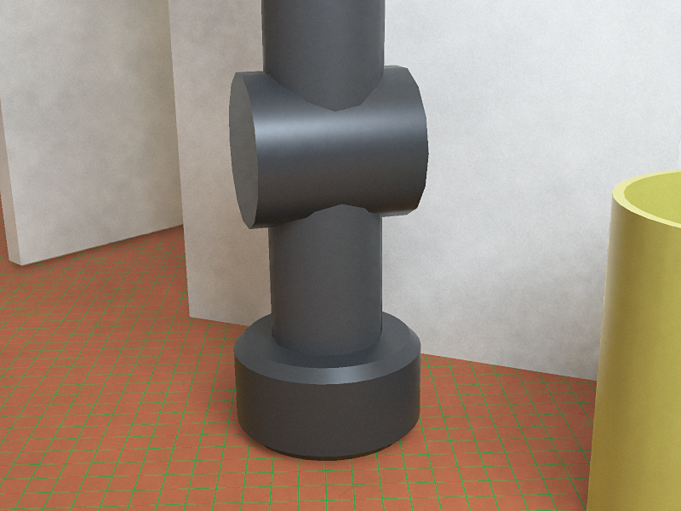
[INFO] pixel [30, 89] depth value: 50 cm.
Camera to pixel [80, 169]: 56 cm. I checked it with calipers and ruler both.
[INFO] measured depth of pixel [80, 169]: 56 cm.
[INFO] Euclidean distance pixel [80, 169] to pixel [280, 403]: 29 cm.
